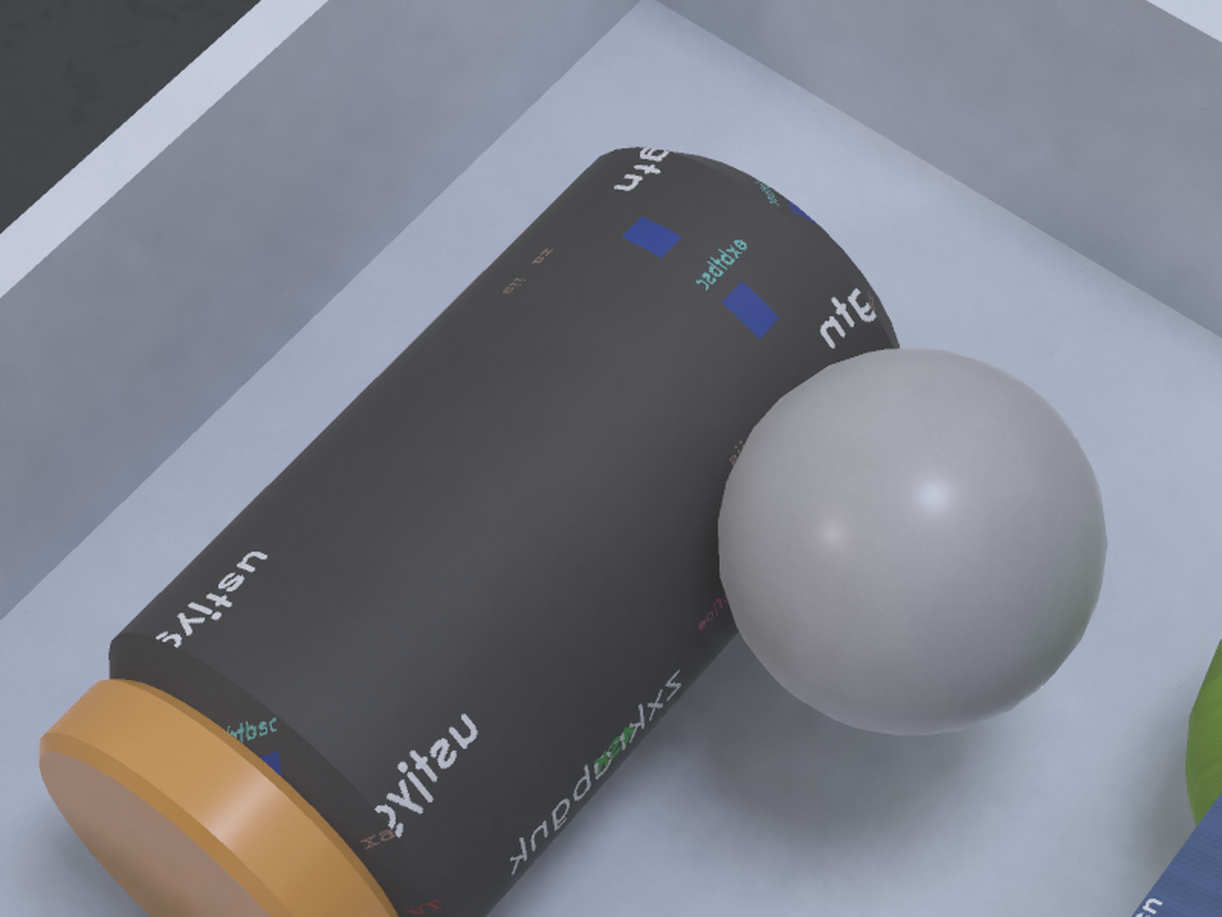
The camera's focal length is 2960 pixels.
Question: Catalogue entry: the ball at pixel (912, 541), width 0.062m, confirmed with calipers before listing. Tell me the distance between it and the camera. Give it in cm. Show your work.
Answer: Actual span ≈ 6.2 cm (given)
Edges: (775, 404), (1048, 677)
Span in pixels = √((1048 - 775)² + (677 - 404)²) = 386 px
Distance from the camera = focal length × actual span / span in pixels = 2960 × 6.2 / 386 = 47.5 cm
